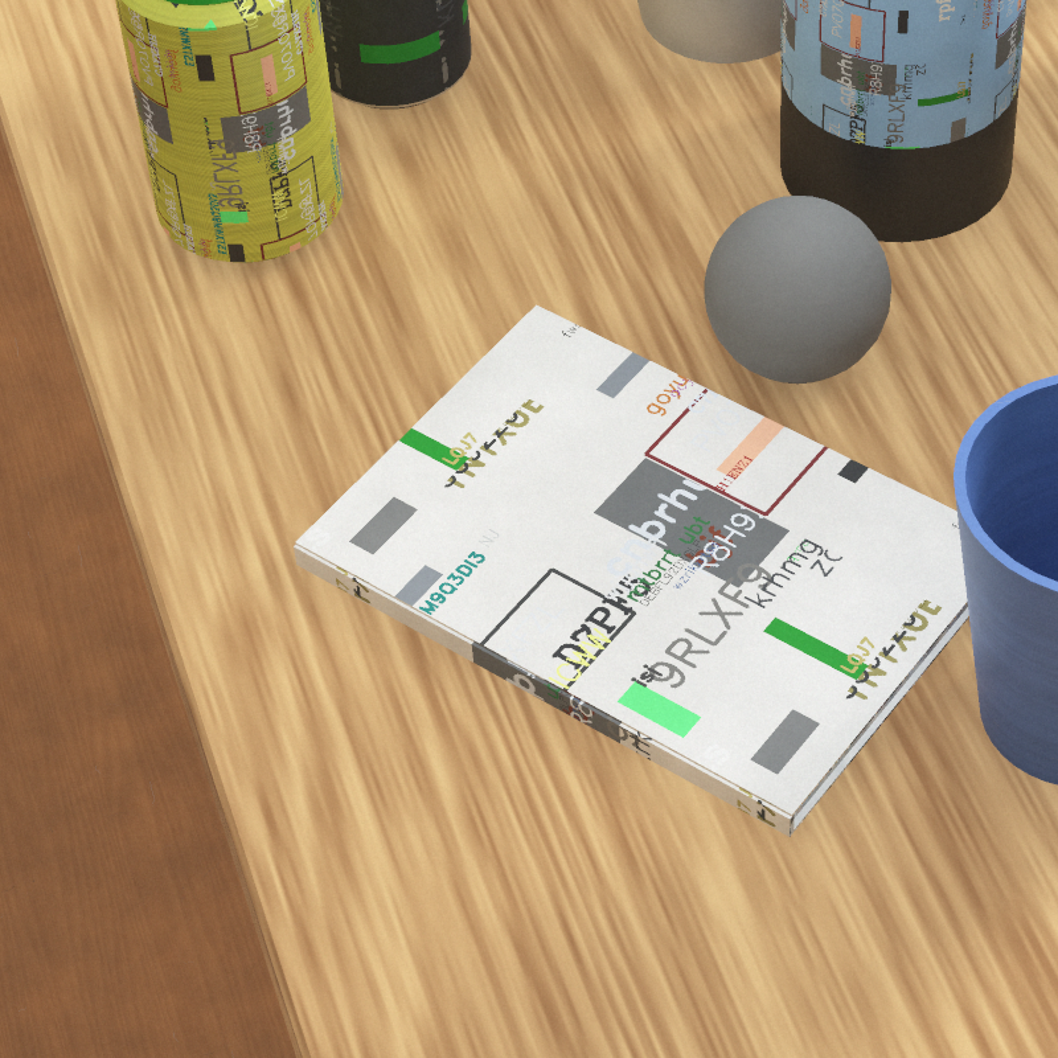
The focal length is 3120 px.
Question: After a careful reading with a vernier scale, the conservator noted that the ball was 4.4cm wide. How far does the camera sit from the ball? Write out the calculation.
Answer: Physical span ≈ 4.4 cm, as given
Edge pixels: (705, 289), (890, 289)
Span in pixels = 890 − 705 = 185 px
Distance = focal length × physical span ÷ span in pixels = 3120 × 4.4 ÷ 185 = 74.2 cm
